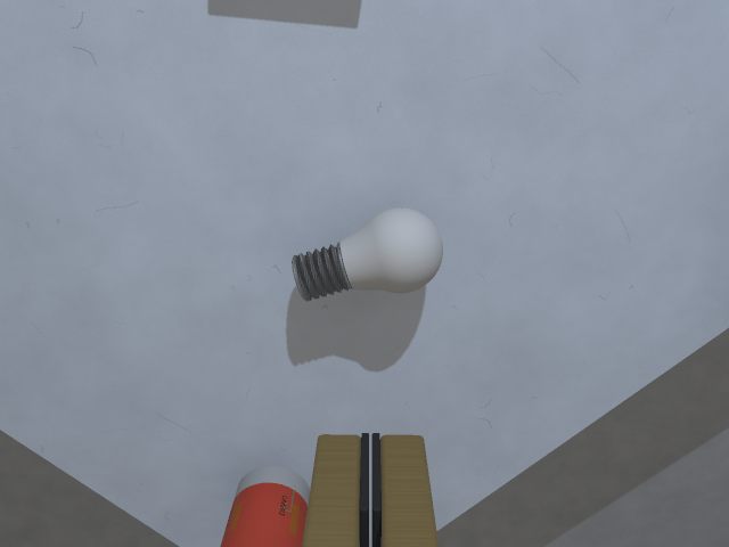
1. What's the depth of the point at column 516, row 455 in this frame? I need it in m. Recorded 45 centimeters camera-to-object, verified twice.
0.45 meters.
